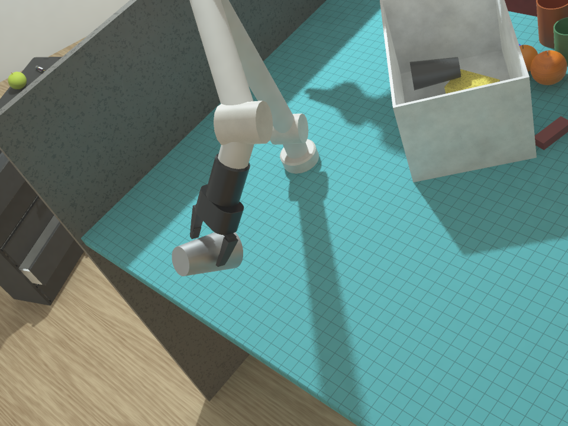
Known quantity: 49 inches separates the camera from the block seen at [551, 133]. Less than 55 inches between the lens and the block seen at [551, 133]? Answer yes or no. Yes
